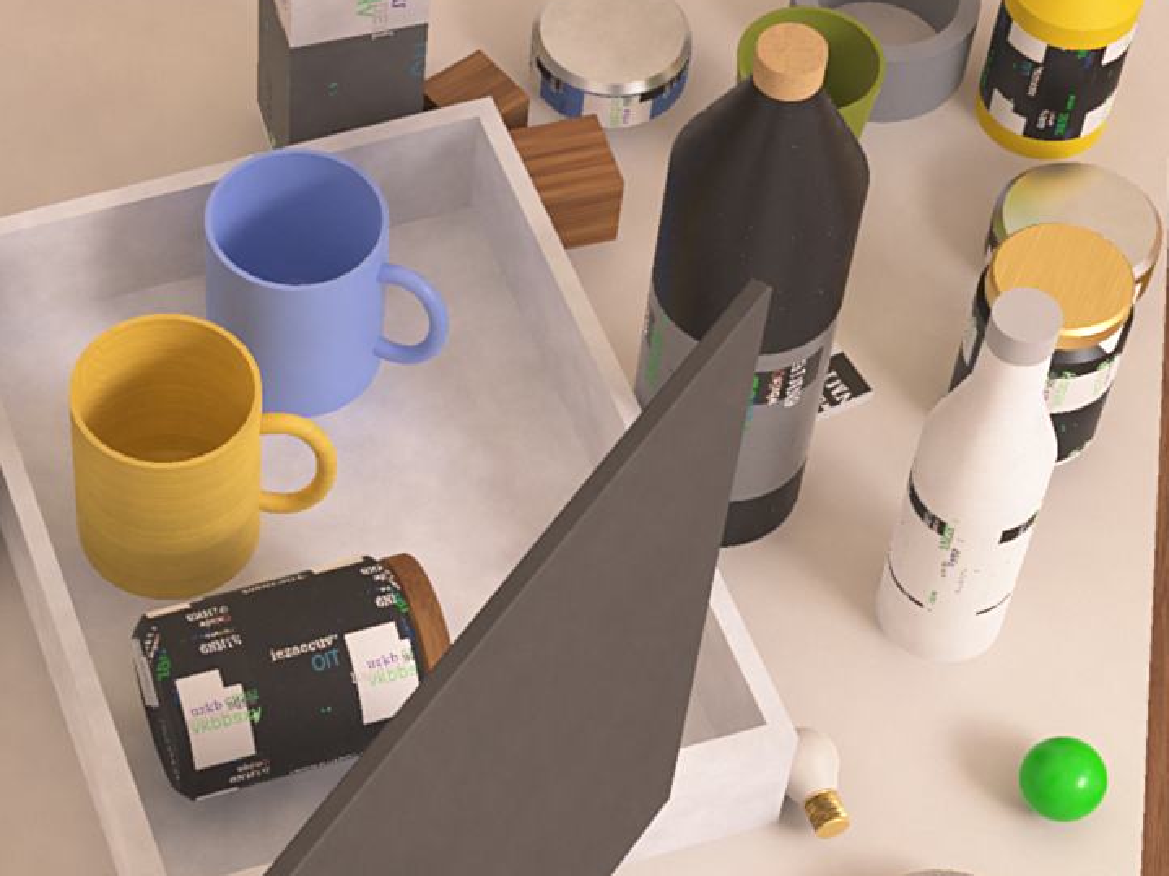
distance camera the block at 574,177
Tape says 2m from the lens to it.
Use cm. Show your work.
Distance from the camera ≈ 200.0 cm (from the question)
No estimate is needed, so the answer is 200.0 cm.
